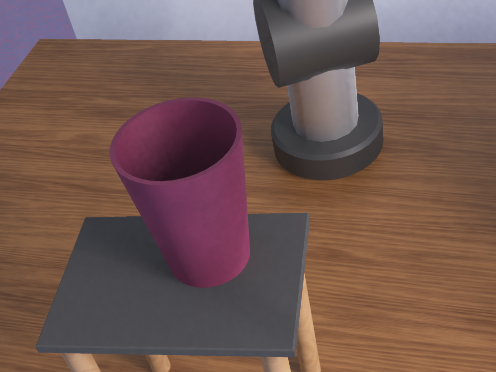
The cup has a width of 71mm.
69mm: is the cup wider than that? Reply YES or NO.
YES.
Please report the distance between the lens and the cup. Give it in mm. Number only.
452
